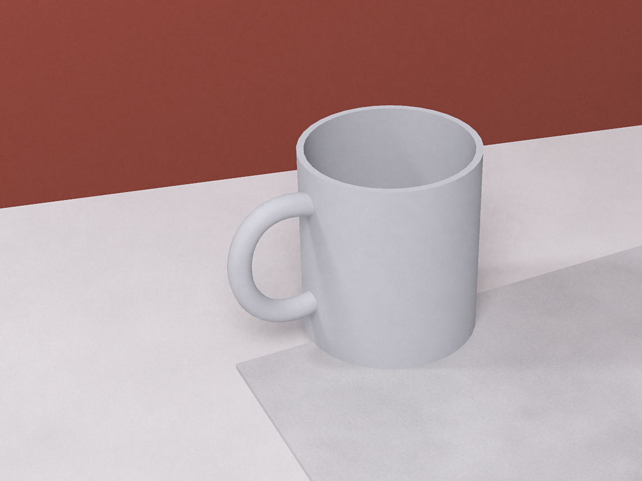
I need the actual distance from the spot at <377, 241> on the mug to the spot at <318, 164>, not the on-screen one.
I'd say 6.2 centimetres.

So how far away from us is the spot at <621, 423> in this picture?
Approximately 49.8 centimetres.

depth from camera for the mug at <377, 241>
49.9 centimetres, roughly.

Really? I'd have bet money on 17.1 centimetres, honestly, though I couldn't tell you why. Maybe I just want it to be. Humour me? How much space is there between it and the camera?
It's 49.9 centimetres away.

